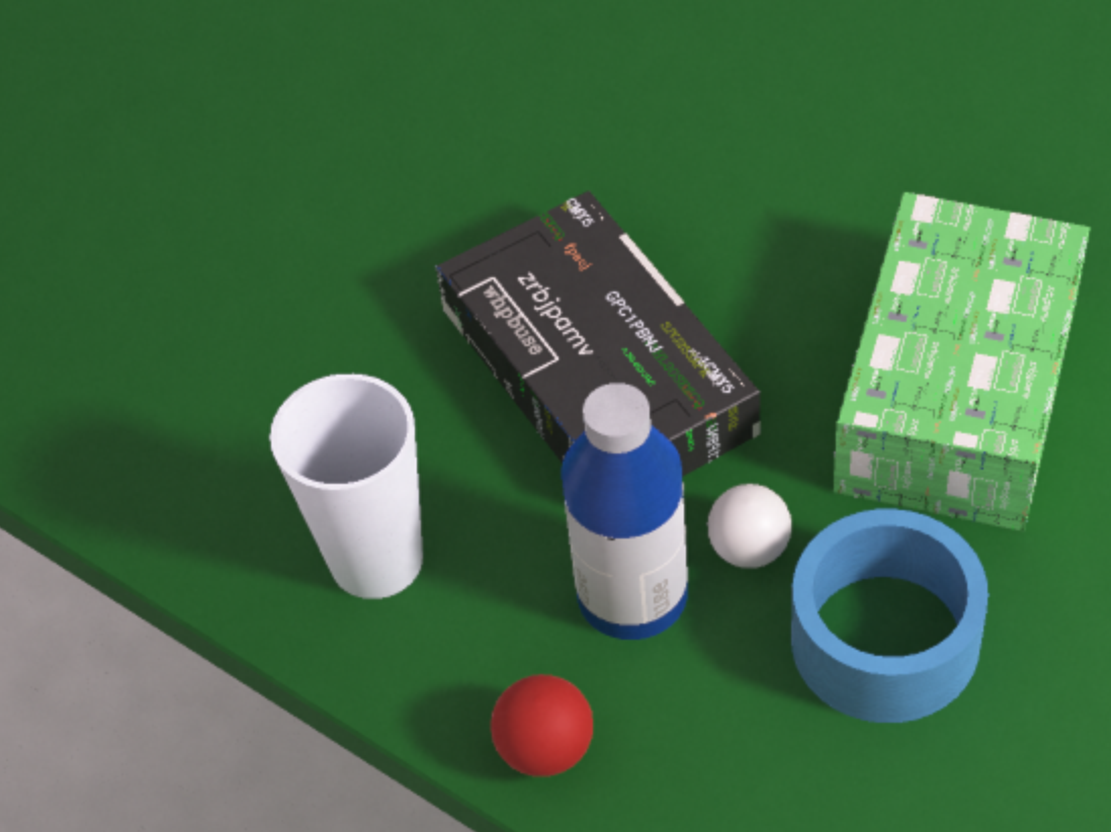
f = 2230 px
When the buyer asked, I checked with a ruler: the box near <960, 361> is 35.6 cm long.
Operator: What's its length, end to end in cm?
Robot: It's 35.6 cm long.
